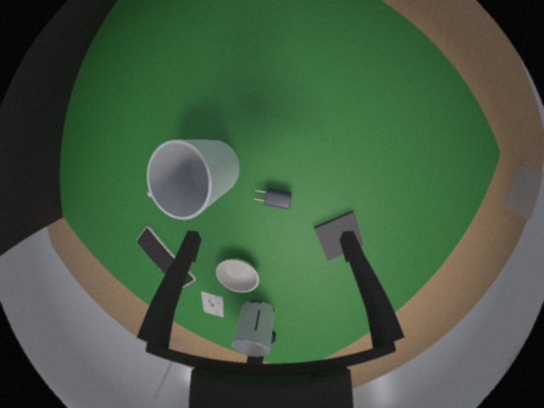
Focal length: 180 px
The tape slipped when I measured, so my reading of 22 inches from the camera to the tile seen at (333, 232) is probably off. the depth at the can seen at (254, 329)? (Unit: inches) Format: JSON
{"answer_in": 10.8}
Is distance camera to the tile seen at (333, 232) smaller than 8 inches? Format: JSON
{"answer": false}
